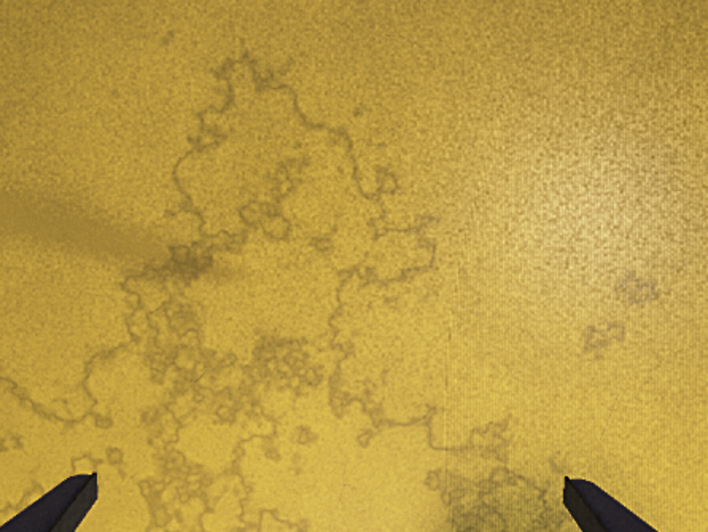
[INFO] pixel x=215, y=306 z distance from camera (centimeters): 20
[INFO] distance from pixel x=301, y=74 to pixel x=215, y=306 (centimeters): 7
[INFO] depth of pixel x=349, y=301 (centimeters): 20
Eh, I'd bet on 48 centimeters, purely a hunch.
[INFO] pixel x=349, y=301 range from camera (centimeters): 20
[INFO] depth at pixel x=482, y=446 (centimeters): 21
